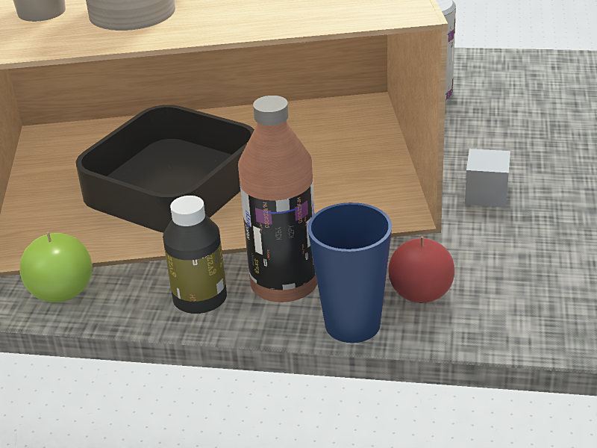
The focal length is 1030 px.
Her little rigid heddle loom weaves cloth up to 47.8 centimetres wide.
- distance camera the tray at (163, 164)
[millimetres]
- 1180 mm
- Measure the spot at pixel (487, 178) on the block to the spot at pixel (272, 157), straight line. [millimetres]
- 280 mm
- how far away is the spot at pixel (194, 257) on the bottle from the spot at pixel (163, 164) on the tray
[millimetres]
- 270 mm
